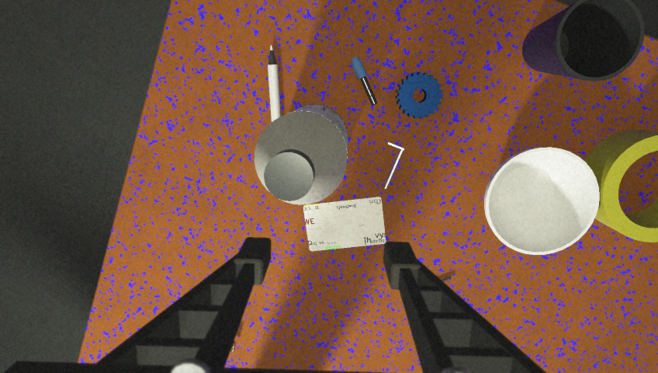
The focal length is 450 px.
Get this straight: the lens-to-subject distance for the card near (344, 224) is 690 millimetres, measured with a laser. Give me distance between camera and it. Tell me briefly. The depth of the card near (344, 224) is 690 millimetres.
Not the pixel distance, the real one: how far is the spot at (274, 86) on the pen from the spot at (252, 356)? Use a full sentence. The segment joining the spot at (274, 86) on the pen and the spot at (252, 356) has a length of 442 millimetres.
